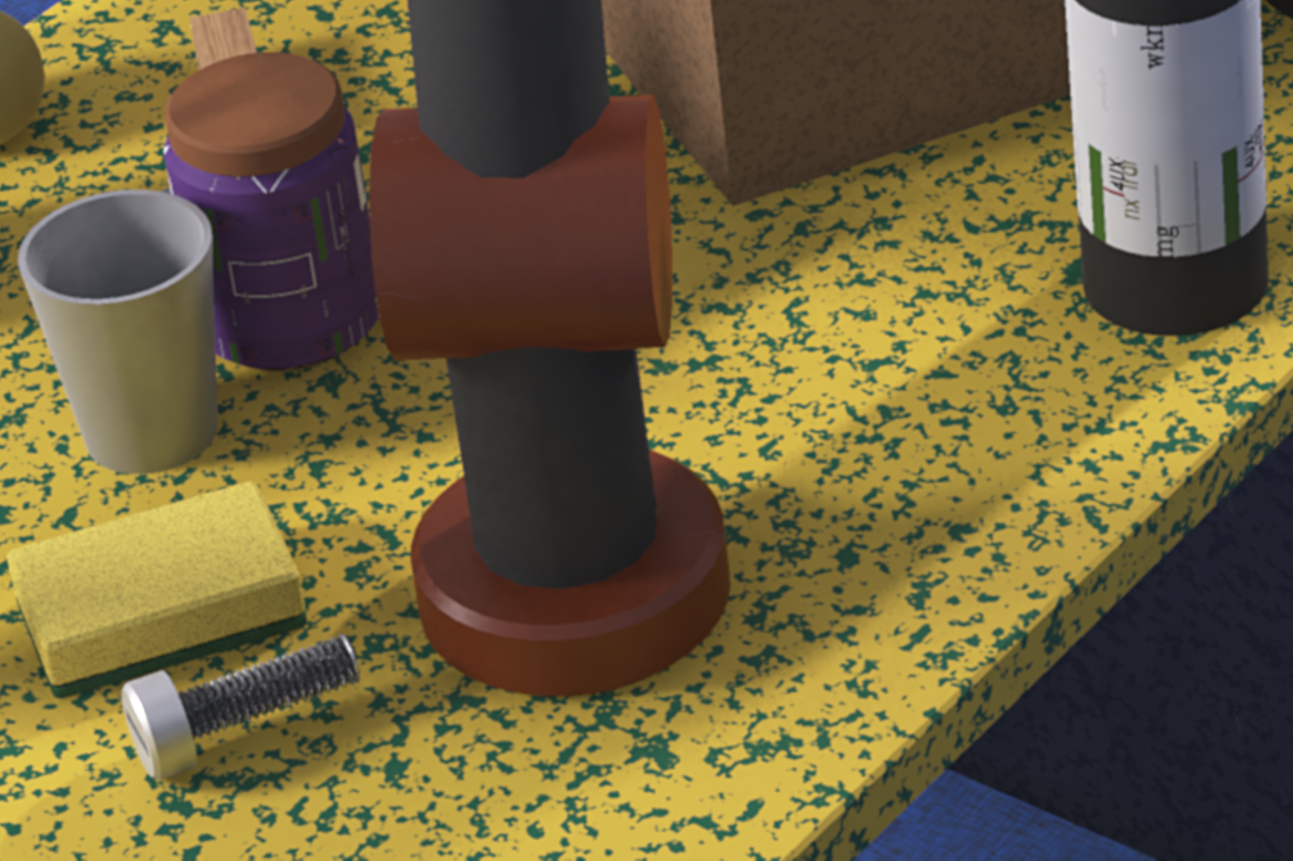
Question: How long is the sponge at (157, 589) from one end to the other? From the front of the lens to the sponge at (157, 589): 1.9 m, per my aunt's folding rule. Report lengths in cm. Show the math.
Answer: Distance from the camera = 190.0 cm, as given
Opposite edges: (27, 627), (287, 550)
Apparent span = √((287 - 27)² + (627 - 550)²) = 271 px
Focal length ≈ 5000 px
Physical span = distance from the camera × apparent span / focal length = 190.0 × 271 / 5000 = 10.3 cm
